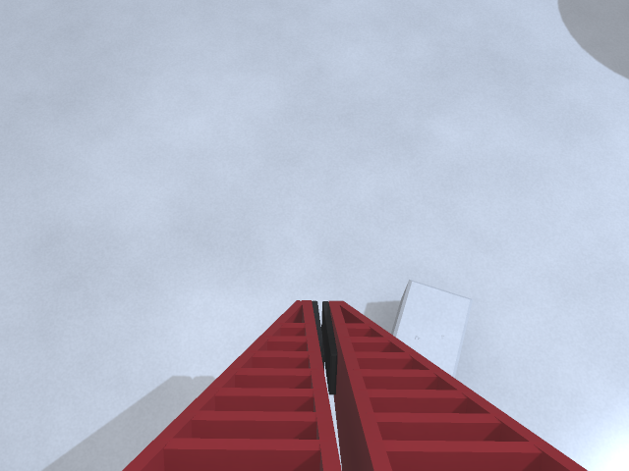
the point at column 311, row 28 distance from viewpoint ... 24.9 cm
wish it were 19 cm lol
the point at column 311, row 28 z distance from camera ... 24.9 cm
